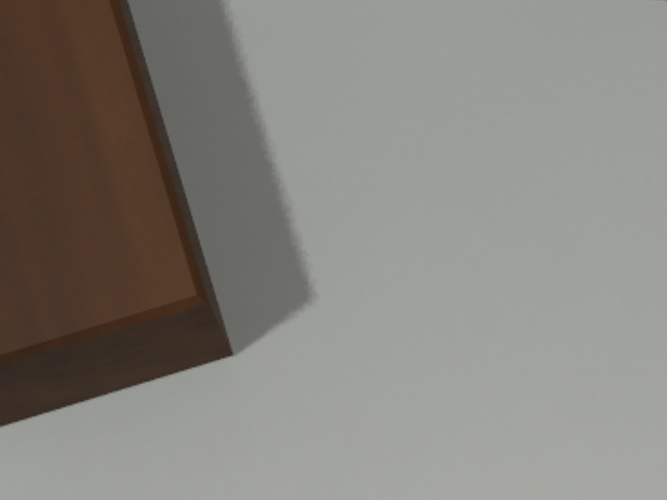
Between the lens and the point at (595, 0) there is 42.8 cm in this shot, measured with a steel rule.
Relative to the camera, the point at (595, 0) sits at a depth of 42.8 cm.
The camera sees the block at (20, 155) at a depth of 38.2 cm.
